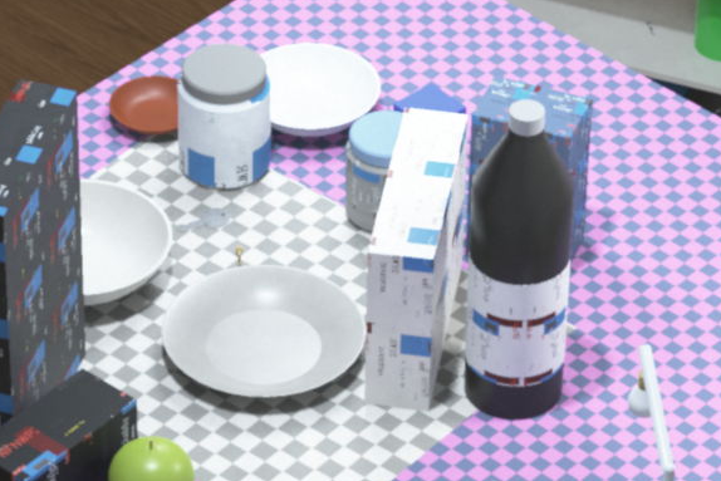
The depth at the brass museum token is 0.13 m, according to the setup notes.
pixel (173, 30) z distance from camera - 5.67 m
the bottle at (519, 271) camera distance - 3.72 m
